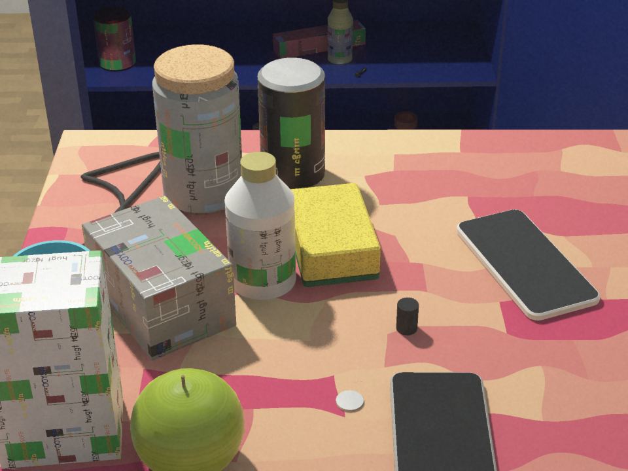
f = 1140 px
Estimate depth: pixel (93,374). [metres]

0.819 meters

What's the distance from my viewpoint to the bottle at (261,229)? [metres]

0.981 meters

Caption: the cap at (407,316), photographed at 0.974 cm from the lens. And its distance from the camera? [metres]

0.974 cm can't be right. It looks like about 0.974 meters.

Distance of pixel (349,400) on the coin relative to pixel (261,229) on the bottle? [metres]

0.168 meters

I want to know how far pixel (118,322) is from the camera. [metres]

1.003 meters

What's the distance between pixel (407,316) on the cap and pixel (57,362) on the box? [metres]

0.309 meters

